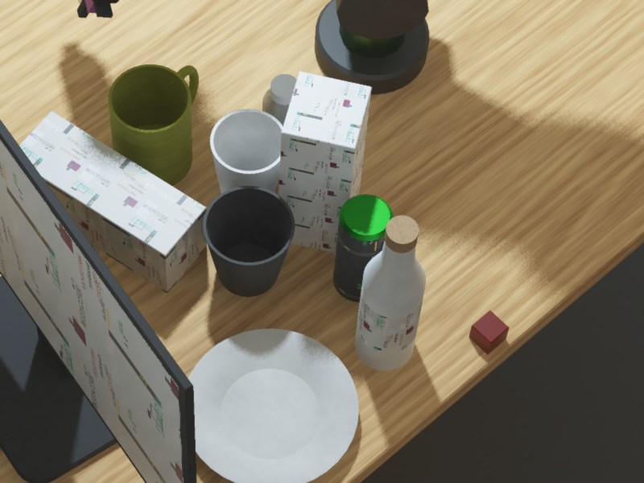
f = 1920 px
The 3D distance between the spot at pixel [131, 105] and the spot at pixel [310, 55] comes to 0.2 meters.
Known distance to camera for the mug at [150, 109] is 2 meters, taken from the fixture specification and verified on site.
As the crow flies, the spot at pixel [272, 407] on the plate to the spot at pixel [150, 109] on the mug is 0.4 meters.
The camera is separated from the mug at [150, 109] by 2 meters.
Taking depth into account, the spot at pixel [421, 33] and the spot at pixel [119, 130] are 0.4 meters apart.
